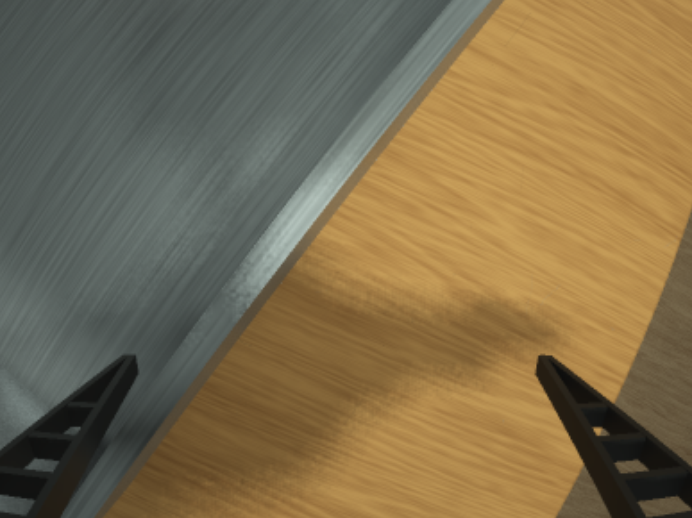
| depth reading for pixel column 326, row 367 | 19.3 cm |
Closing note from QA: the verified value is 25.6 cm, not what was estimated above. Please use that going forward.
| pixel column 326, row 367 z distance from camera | 25.6 cm |
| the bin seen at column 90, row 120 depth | 24.7 cm |
